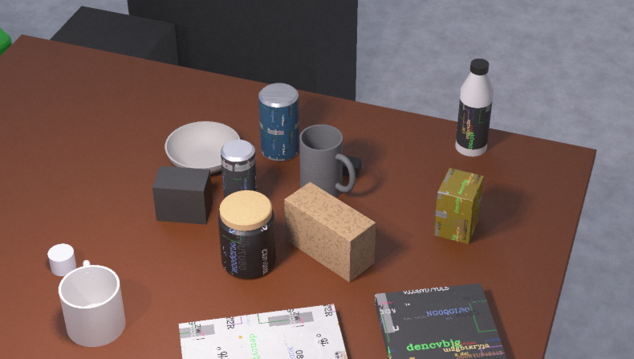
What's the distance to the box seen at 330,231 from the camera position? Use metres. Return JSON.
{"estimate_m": 1.72}
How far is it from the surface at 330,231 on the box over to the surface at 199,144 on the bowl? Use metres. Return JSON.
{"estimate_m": 0.38}
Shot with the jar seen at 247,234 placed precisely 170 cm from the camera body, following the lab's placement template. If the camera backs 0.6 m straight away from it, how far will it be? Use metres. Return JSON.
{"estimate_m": 2.3}
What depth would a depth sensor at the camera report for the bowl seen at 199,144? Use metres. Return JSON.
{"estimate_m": 2}
